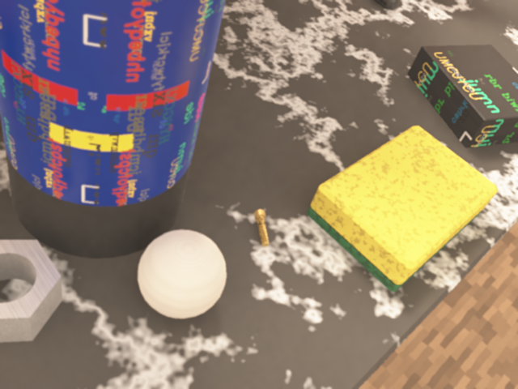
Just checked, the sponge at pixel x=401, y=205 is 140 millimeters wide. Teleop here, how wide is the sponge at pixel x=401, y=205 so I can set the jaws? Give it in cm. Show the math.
Physical size = 14.0 cm, as given
So the width is 14.0 cm.
